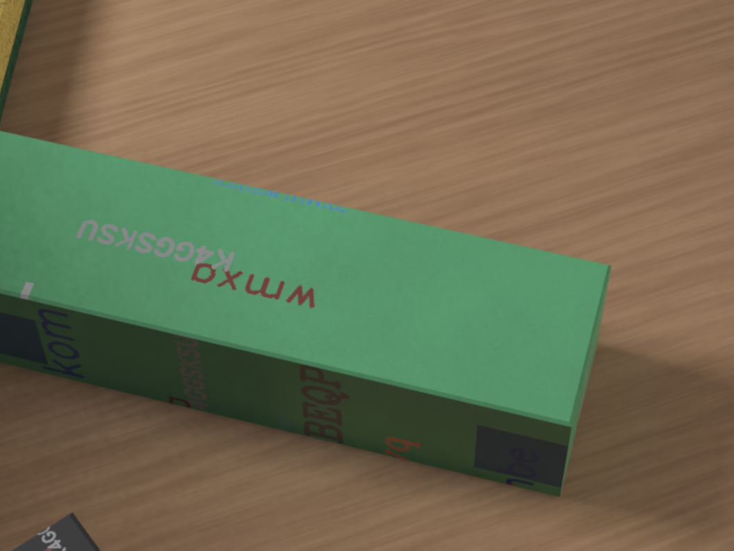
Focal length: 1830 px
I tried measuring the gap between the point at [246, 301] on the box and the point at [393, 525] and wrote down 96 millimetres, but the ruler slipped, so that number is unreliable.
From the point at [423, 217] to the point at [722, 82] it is 103 millimetres.
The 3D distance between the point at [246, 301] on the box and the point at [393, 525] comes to 68 millimetres.
